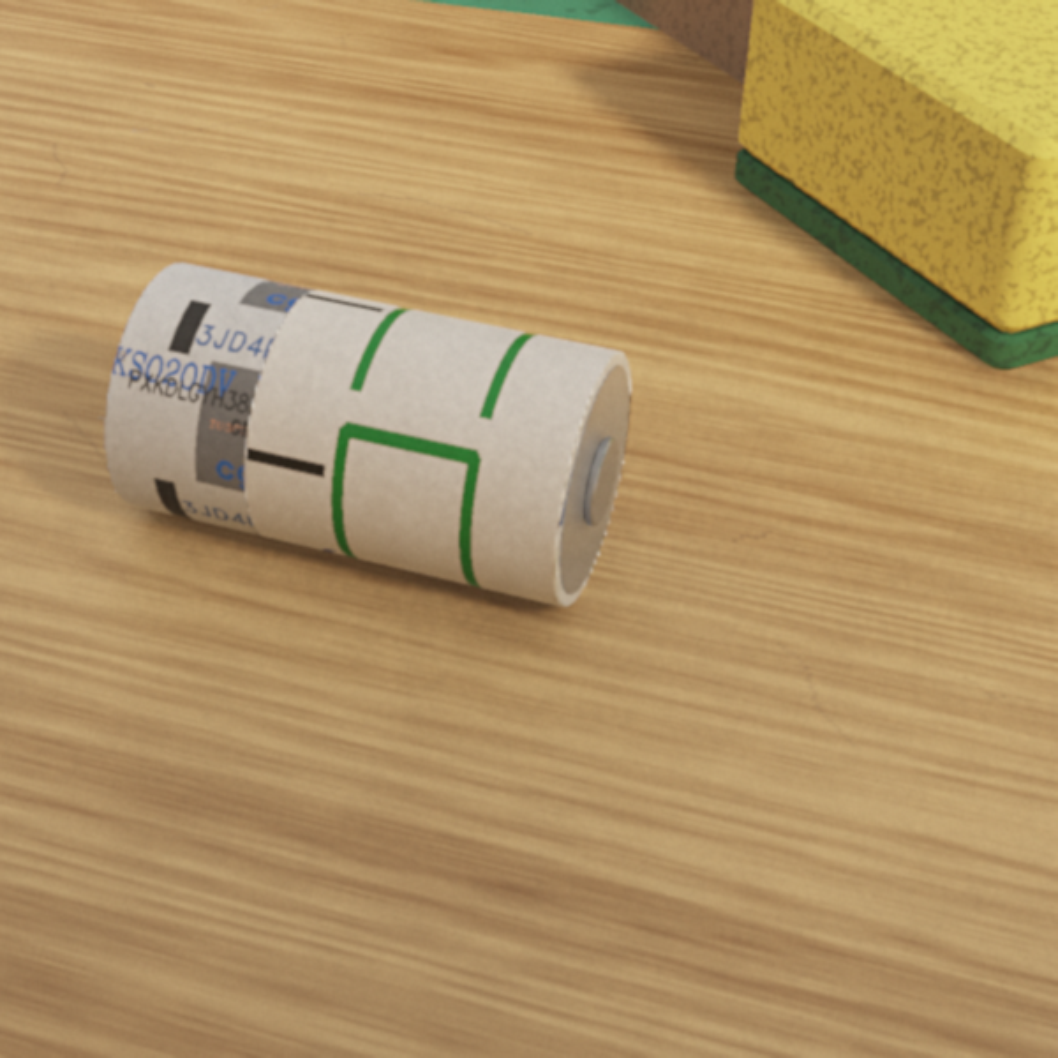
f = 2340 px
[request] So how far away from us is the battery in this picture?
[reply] 0.29 meters
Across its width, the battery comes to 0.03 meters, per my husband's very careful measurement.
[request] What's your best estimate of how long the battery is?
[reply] 0.06 meters
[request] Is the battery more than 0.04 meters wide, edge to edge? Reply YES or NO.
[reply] NO
